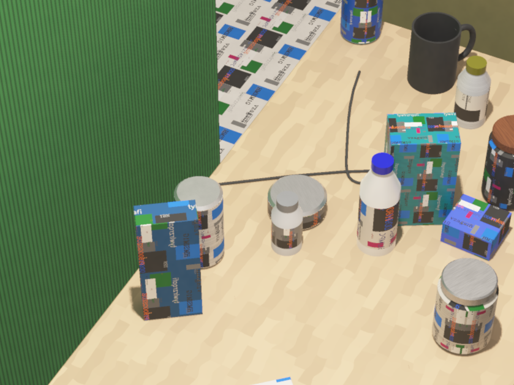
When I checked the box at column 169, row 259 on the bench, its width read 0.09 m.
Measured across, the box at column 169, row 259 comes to 0.09 m.
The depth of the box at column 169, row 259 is 2.16 m.
